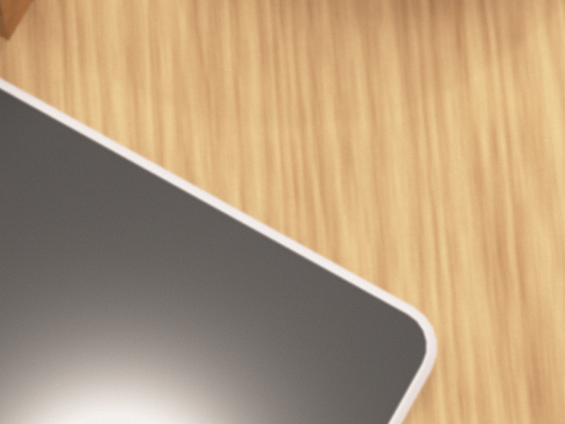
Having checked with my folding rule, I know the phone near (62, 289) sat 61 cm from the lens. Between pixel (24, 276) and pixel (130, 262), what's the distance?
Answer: about 2 cm
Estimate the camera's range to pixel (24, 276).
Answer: about 61 cm
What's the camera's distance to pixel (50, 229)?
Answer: about 61.3 cm
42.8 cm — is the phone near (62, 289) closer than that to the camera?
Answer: no
